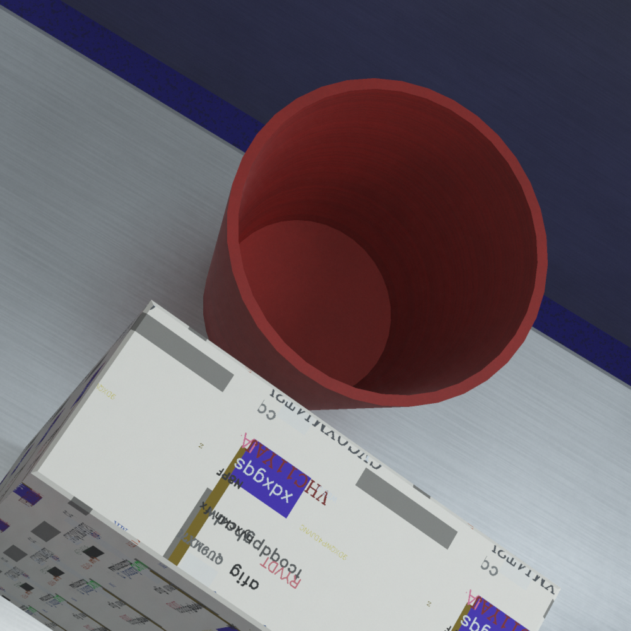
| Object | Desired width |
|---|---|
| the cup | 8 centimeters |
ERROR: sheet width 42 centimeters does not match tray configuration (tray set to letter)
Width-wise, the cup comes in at 9 centimeters.
